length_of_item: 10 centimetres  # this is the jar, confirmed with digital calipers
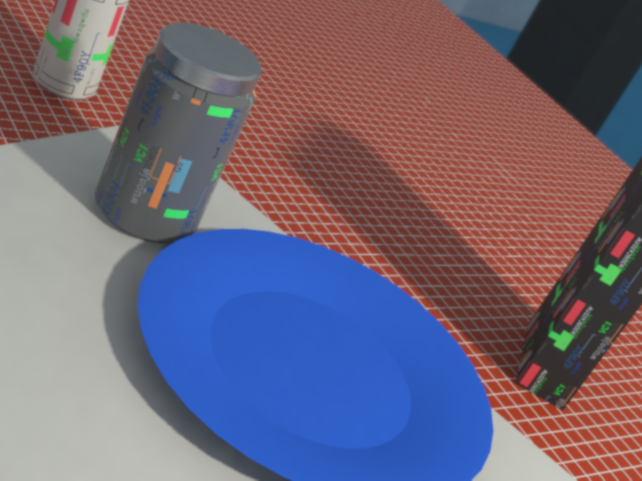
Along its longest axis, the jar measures 10 centimetres.
